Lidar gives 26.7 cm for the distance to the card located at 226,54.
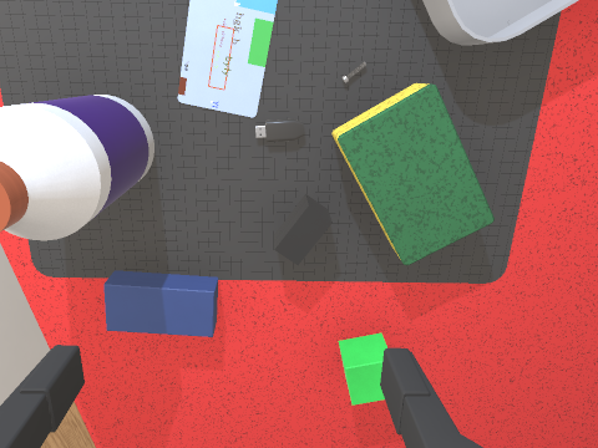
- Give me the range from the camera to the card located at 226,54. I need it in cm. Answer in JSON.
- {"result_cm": 26.7}
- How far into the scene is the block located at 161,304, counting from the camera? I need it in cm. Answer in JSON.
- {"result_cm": 29.7}
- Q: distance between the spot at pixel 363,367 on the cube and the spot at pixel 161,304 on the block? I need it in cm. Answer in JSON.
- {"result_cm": 14.8}
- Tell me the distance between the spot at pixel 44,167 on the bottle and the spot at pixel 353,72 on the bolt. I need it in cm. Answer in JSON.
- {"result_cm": 18.5}
